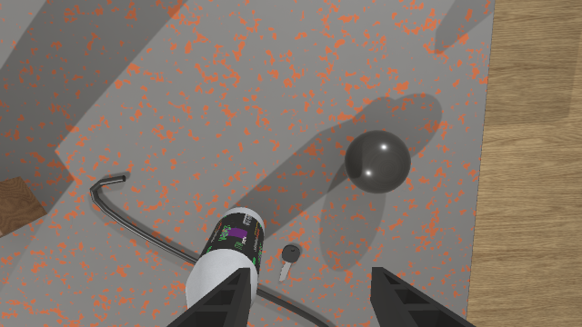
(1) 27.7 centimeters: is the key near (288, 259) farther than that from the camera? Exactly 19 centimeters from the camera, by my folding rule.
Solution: no
